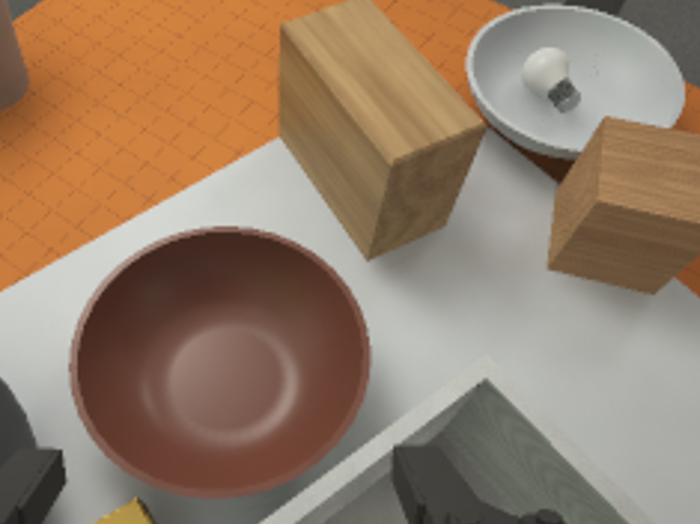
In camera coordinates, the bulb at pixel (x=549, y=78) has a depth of 348mm.
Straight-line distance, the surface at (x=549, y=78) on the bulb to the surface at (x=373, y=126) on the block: 141mm.
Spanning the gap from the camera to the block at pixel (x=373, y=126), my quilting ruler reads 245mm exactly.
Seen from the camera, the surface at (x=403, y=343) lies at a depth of 266mm.
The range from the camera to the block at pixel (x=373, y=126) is 245mm.
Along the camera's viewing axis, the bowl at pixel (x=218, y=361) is 245mm out.
